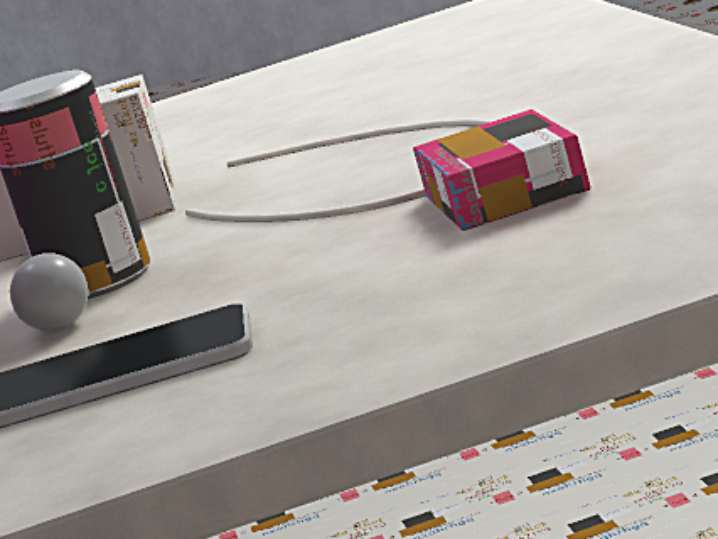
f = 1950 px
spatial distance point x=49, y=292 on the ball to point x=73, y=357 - 7.4 centimeters
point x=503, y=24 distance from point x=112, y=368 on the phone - 69.7 centimeters
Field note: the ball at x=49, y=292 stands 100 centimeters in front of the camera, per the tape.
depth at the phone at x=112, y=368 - 90.7 centimeters
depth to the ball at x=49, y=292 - 100 centimeters
